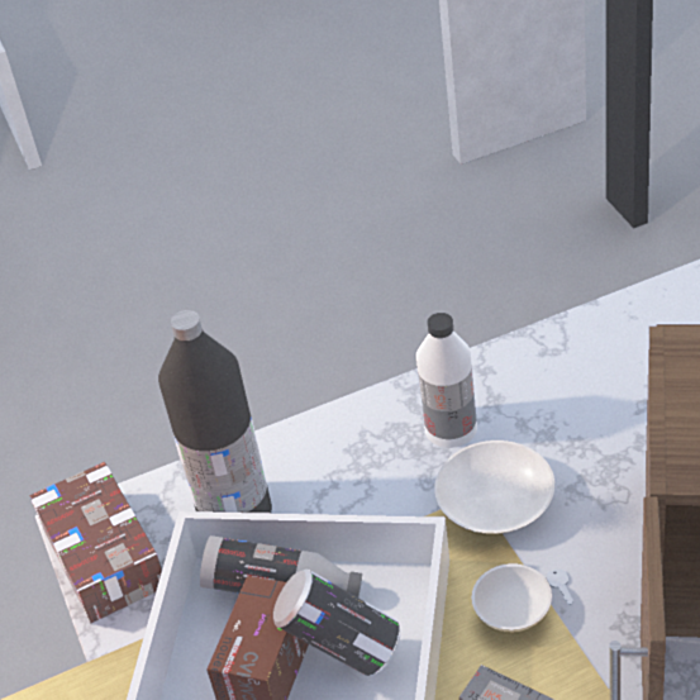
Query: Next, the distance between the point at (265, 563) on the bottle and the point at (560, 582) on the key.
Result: 1.1 feet
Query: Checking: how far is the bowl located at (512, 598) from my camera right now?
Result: 5.5 feet
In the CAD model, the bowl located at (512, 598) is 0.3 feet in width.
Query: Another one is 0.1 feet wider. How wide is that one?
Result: 0.4 feet
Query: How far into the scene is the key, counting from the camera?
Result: 5.9 feet
